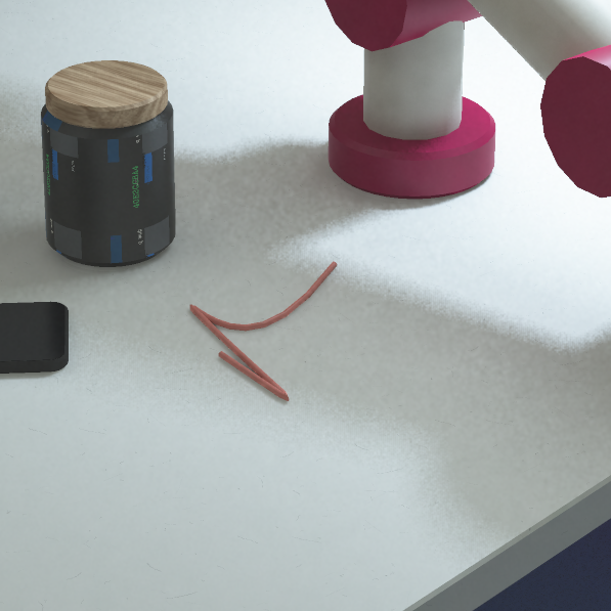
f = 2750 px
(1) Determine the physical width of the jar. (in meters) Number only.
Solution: 0.08
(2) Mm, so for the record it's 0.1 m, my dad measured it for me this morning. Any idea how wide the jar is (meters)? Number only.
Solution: 0.1
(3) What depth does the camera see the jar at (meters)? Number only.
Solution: 2.09
